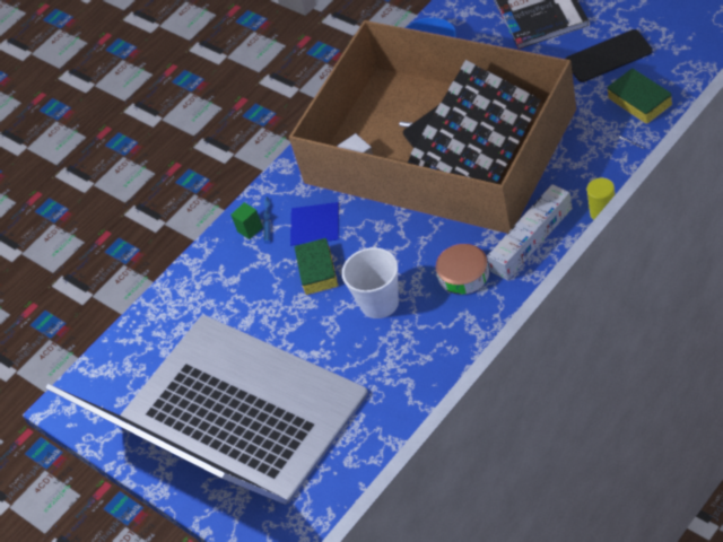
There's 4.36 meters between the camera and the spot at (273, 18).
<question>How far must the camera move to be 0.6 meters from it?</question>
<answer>3.76 meters.</answer>
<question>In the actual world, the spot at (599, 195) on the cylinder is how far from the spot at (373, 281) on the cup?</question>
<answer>0.4 meters.</answer>
